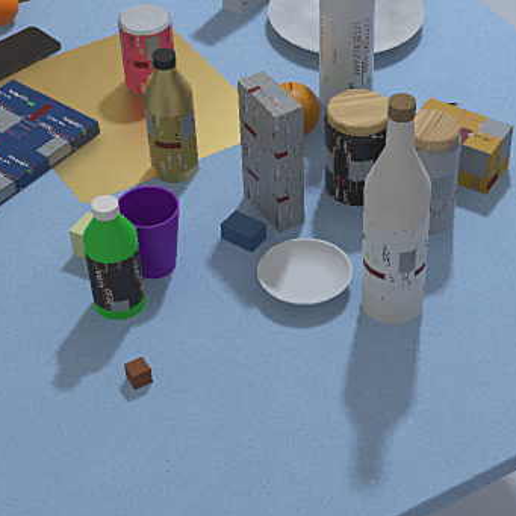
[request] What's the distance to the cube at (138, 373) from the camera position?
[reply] Its depth is about 1.56 meters.
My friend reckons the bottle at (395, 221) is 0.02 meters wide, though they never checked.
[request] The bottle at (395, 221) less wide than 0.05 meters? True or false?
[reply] false
